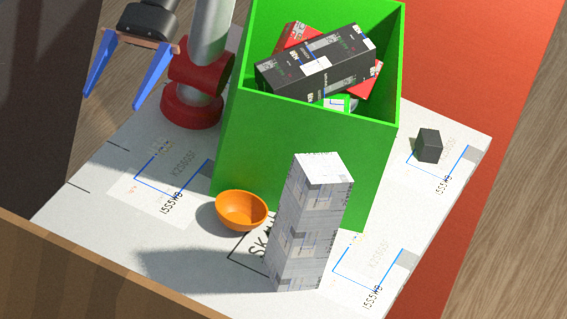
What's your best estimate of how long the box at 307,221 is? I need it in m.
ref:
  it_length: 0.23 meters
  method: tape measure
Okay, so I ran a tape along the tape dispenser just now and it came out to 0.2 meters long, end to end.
Based on your figure, 0.23 meters.
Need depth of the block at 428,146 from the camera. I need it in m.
The depth is 3.06 meters.
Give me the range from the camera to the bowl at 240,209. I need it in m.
2.85 meters.
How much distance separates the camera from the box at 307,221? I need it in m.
Depth: 2.64 meters.
